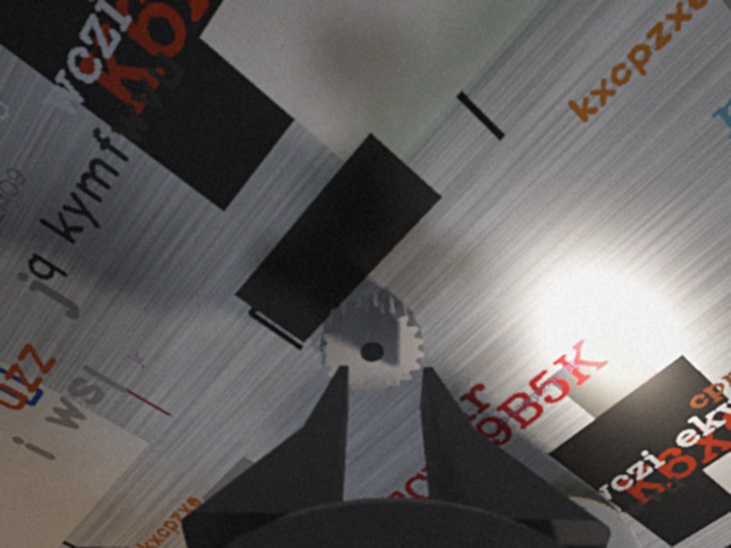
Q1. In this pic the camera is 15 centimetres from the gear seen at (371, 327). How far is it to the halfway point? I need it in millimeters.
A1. 75

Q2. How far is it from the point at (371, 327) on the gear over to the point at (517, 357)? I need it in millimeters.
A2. 57

